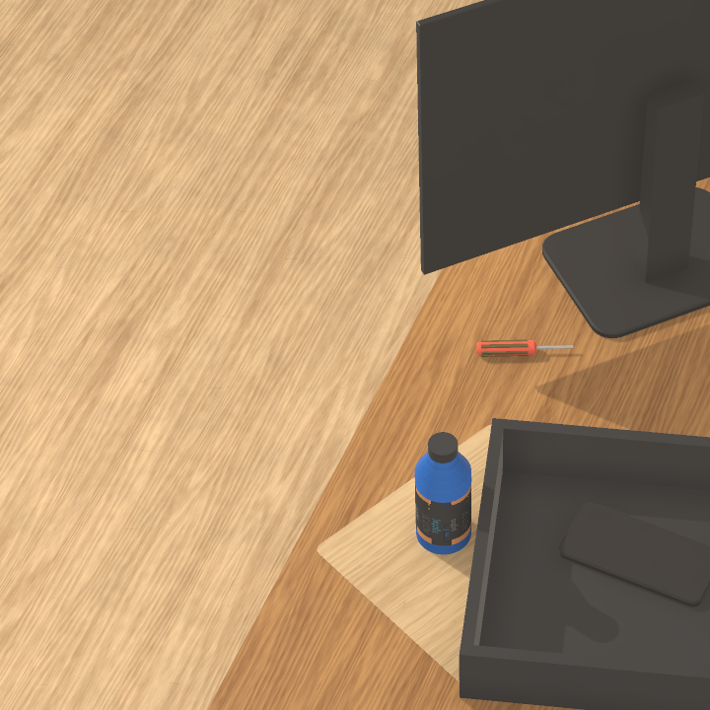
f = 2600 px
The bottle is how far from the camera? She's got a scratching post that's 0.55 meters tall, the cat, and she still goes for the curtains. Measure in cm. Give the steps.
Physical span ≈ 5.6 cm
Edges: (415, 493), (470, 493)
Span in the image = 470 − 415 = 55 px
Depth = focal length × physical span ÷ span in the image = 2600 × 5.6 ÷ 55 = 264.7 cm
